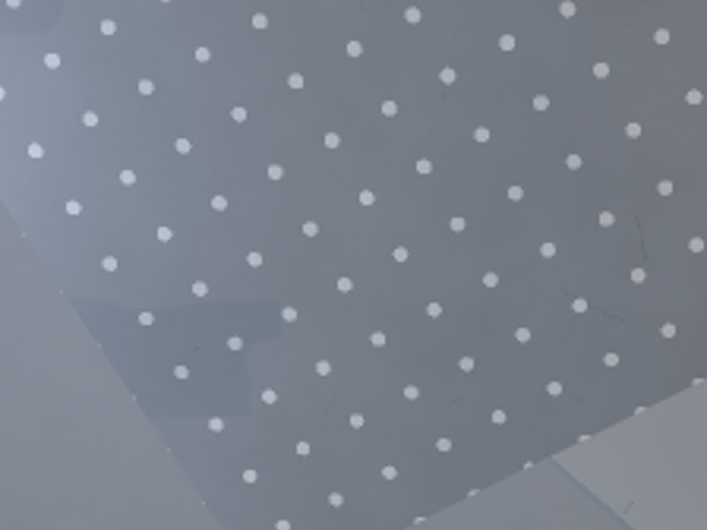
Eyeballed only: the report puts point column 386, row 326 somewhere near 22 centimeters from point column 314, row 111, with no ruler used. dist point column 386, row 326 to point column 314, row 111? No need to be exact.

approx. 6 centimeters

